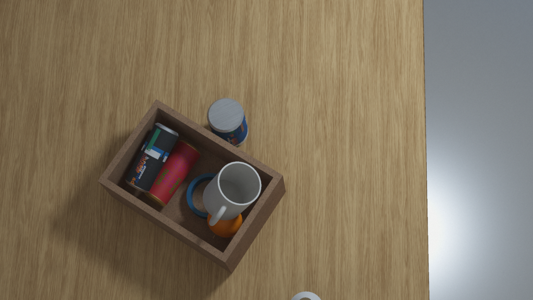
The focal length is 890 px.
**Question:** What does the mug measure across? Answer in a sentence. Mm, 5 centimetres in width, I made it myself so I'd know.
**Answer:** The width of the mug is 5 centimetres.

